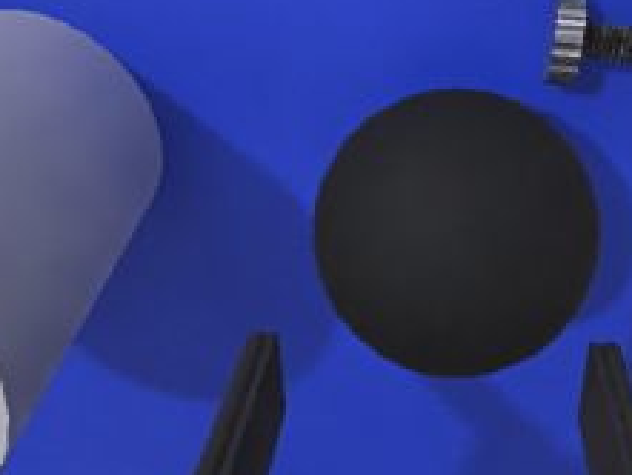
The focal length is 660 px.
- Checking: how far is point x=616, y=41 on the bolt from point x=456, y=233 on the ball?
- Roughly 52 mm.
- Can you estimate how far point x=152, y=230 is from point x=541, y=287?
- Roughly 116 mm.
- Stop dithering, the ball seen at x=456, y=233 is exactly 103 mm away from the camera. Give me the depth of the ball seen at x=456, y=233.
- 103 mm.
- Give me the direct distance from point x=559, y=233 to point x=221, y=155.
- Roughly 92 mm.
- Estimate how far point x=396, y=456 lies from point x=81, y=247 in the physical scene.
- Roughly 126 mm.
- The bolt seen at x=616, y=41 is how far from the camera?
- Roughly 116 mm.
